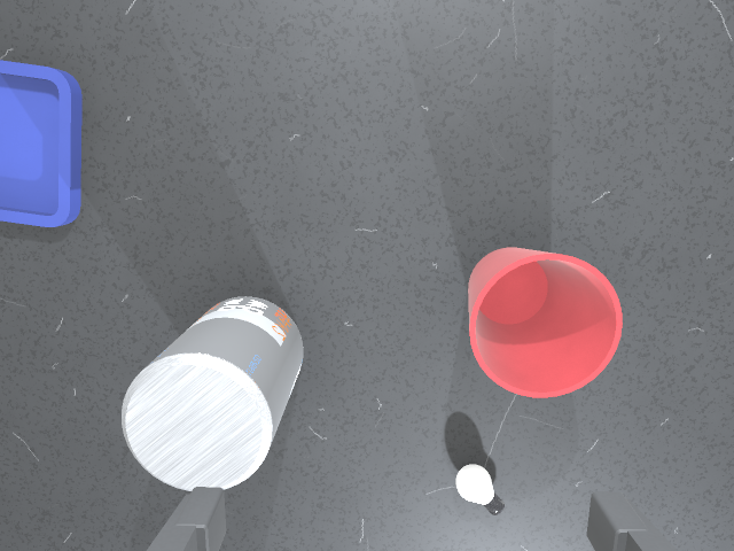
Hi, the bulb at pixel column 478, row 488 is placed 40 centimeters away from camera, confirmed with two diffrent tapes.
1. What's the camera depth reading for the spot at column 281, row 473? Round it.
Approximately 43 centimeters
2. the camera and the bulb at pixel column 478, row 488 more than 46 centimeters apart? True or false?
False
